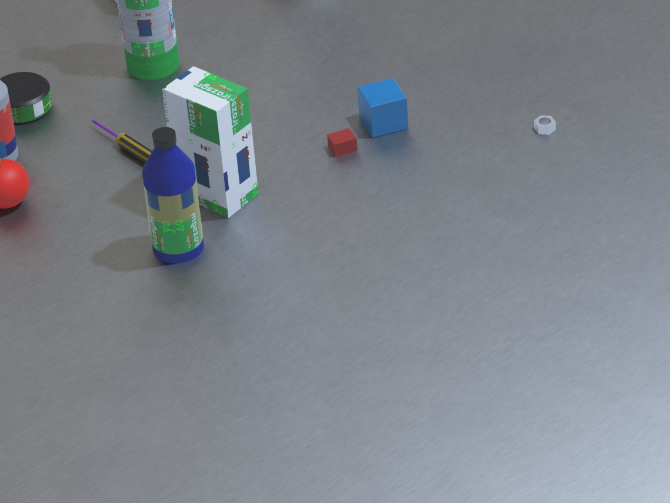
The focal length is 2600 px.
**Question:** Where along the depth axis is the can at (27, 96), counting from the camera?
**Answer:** 362cm

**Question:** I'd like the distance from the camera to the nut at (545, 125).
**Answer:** 353cm

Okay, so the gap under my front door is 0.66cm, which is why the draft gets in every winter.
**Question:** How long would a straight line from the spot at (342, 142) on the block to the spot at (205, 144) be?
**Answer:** 23cm

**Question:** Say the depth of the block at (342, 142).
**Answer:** 351cm

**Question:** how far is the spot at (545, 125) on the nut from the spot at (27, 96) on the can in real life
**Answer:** 72cm

